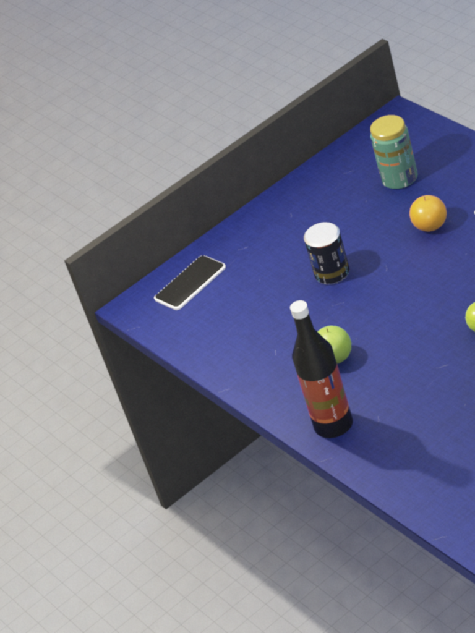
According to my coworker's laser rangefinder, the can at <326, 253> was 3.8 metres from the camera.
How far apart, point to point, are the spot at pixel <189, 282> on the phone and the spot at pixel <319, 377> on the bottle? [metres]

Straight line: 0.61 metres.

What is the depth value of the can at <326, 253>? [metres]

3.8 metres, as you mentioned.

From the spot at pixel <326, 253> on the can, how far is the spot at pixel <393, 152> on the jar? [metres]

I get 0.31 metres.

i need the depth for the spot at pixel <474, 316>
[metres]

3.61 metres.

